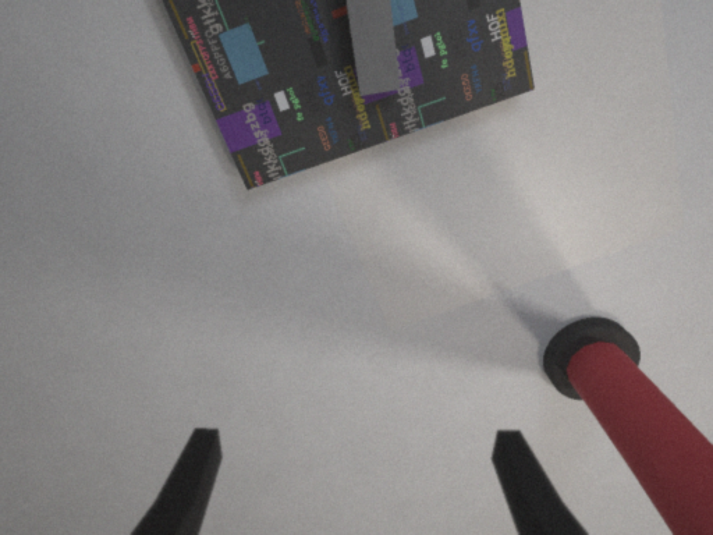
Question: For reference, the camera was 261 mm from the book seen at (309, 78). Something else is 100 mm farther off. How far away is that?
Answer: That would be 361 mm.

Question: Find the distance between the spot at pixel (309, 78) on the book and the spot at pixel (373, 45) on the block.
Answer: I get 43 mm.

